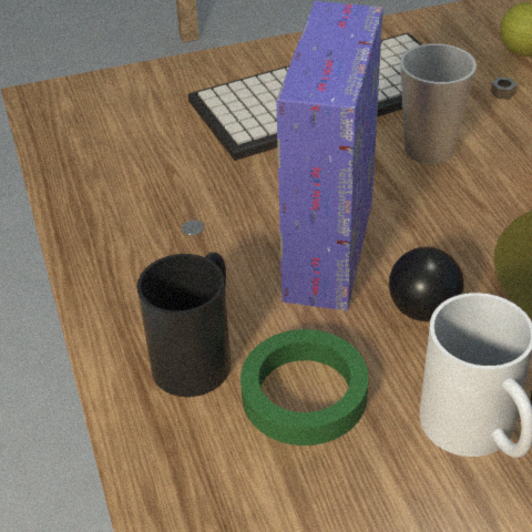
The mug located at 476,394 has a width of 76 millimeters.
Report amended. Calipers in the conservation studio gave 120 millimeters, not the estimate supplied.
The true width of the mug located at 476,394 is 120 millimeters.
